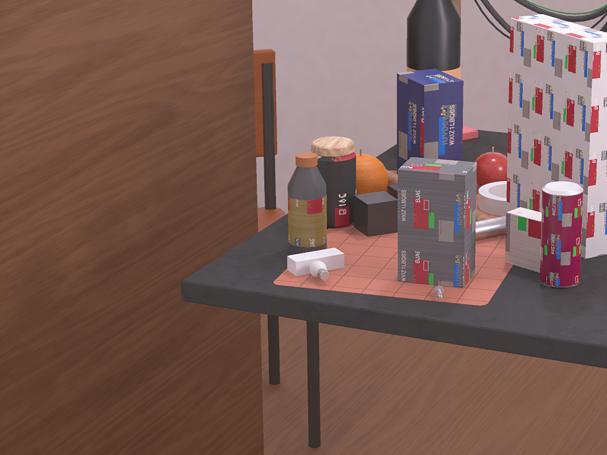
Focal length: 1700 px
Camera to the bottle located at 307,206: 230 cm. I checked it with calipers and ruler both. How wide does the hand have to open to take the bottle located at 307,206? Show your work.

Depth ≈ 230.0 cm (given)
Edges: (288, 204), (326, 203)
Apparent size = √((326 - 288)² + (204 - 203)²) = 38 px
True size = depth × apparent size / focal length = 230.0 × 38 / 1700 = 5.1 cm
